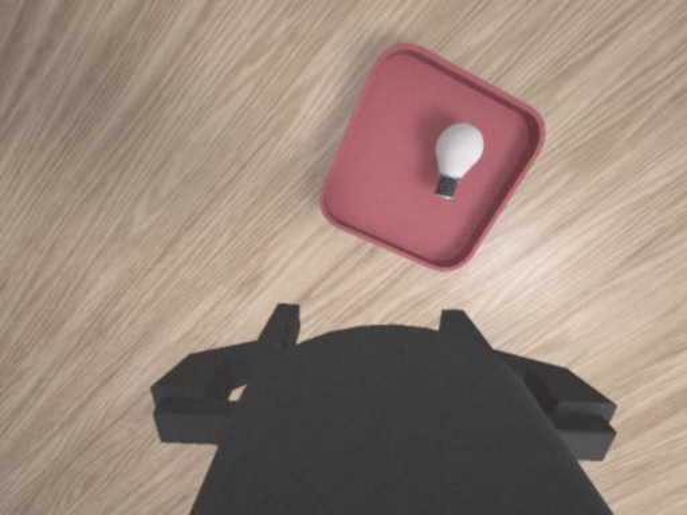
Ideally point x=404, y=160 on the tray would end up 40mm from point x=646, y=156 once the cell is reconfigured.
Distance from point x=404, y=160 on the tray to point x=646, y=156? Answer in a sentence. The Euclidean distance from point x=404, y=160 on the tray to point x=646, y=156 measures 140mm.
